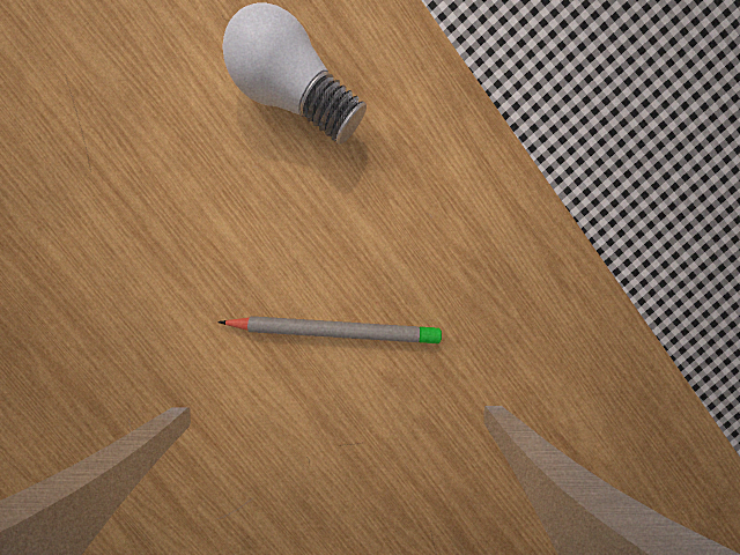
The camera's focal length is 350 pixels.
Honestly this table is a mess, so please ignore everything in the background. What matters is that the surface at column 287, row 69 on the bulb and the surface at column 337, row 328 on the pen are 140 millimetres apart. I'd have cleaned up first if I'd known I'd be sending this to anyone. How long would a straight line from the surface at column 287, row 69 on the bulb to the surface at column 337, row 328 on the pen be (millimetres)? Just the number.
140

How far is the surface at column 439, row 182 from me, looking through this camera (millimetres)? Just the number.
217

